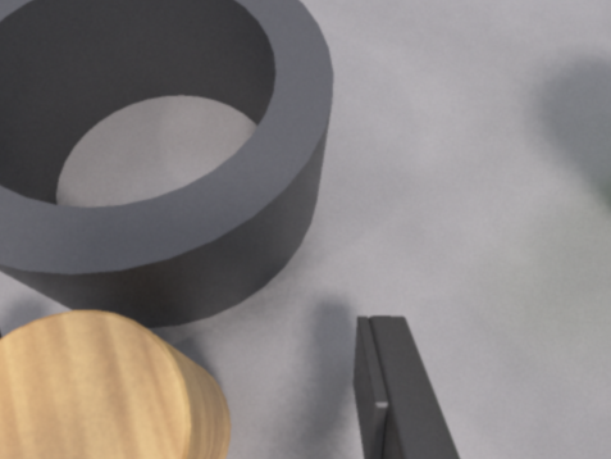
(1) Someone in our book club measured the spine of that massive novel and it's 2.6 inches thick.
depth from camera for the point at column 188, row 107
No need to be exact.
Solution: about 6 inches
